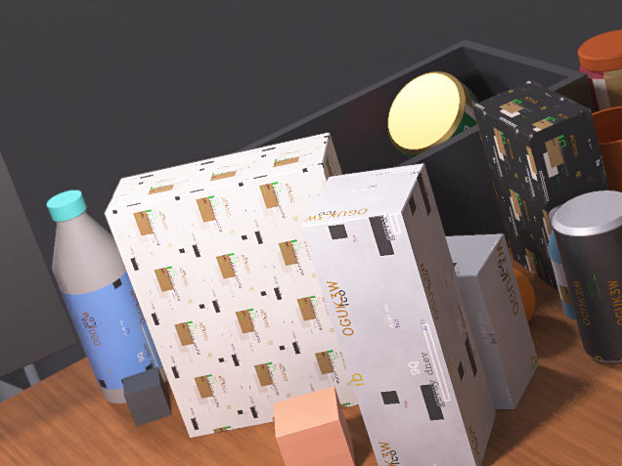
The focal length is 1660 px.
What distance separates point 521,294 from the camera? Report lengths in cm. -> 134.1 centimeters.
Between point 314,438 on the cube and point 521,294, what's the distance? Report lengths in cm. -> The distance is about 22.1 centimeters.
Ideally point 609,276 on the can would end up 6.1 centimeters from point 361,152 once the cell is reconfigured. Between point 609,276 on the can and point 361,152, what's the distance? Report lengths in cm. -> I get 43.6 centimeters.
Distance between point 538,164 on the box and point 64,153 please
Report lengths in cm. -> I'd say 307.3 centimeters.
